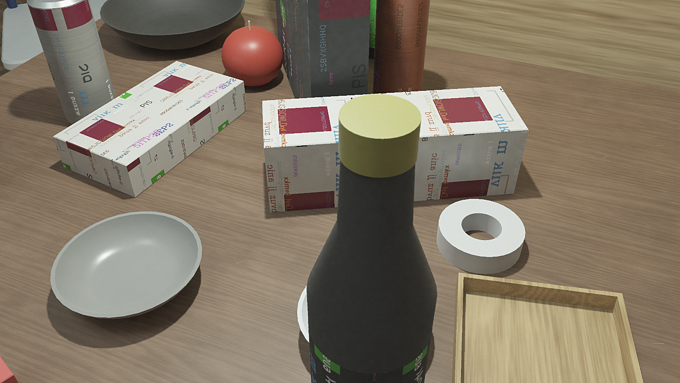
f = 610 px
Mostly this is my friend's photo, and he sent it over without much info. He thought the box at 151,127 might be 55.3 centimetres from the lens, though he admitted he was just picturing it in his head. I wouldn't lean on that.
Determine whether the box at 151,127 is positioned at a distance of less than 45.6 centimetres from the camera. No.
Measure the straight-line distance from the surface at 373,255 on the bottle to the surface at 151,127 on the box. Around 38.4 centimetres.
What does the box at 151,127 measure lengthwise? Around 18 centimetres.
